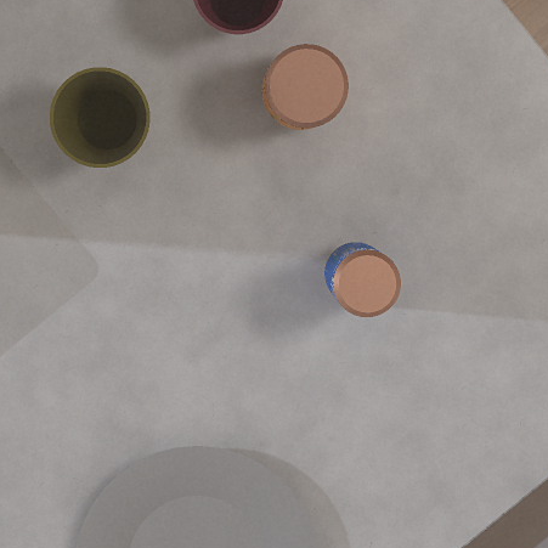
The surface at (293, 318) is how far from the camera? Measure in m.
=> About 1.59 meters.
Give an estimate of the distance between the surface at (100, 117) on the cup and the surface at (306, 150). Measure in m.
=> About 0.18 meters.
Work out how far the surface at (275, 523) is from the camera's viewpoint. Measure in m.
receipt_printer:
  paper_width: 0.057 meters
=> About 1.59 meters.
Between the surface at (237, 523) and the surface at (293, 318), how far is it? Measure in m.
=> About 0.18 meters.
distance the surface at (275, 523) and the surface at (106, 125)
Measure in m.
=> About 0.37 meters.
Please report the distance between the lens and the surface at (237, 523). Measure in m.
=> About 1.59 meters.
